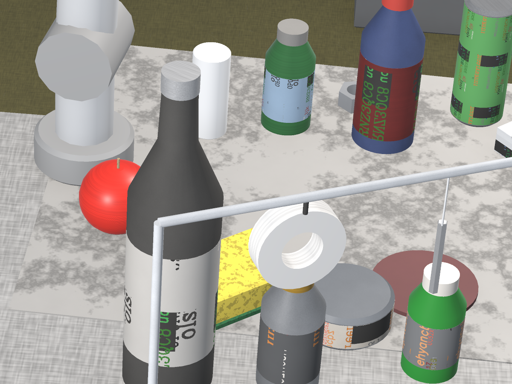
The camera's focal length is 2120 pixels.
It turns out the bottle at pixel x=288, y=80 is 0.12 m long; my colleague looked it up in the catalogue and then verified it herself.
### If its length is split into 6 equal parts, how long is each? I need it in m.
0.02 m.

